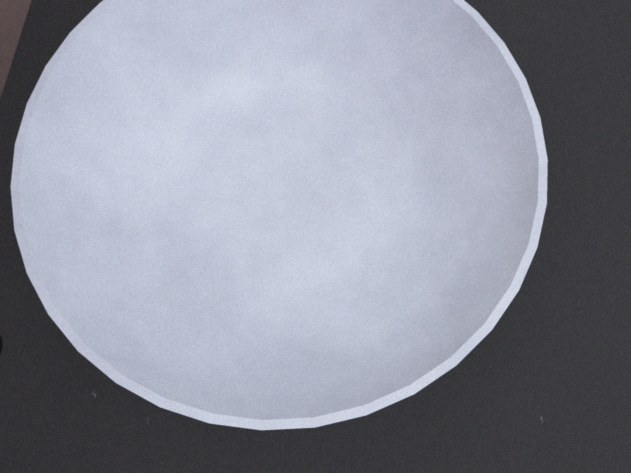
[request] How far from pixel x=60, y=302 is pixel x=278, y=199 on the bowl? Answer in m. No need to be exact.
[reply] Roughly 0.09 m.
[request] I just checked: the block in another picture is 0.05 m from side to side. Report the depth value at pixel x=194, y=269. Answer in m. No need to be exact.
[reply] Roughly 0.26 m.
